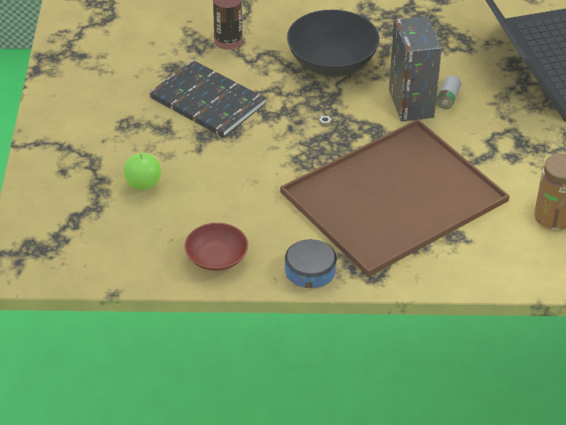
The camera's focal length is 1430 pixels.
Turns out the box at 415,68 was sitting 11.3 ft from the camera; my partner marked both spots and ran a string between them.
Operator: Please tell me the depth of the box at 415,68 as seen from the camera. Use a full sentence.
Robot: In camera coordinates, the box at 415,68 has a depth of 11.3 ft.
